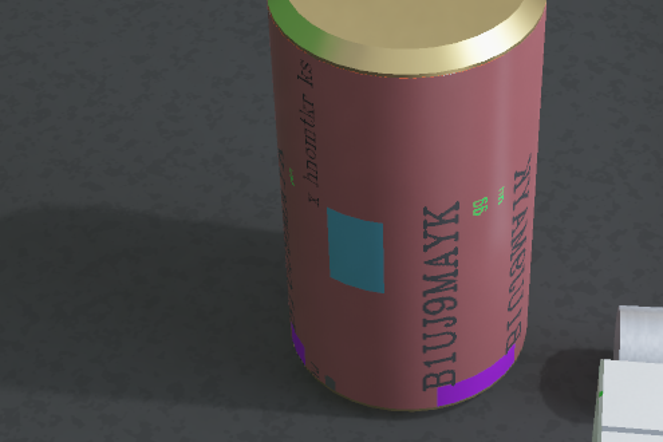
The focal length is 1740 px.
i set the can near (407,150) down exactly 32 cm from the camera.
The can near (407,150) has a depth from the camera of 32 cm.
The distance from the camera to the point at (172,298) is 40.2 cm.
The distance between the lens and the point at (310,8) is 31.8 cm.
